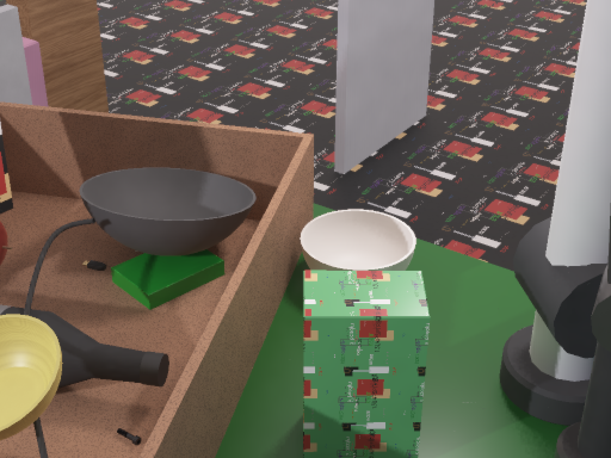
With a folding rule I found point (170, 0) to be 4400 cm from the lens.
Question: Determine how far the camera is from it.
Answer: Roughly 4357 mm. The 4400 cm figure must have the wrong number or unit.

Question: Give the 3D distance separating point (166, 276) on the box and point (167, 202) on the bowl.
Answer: Approx. 133 mm.

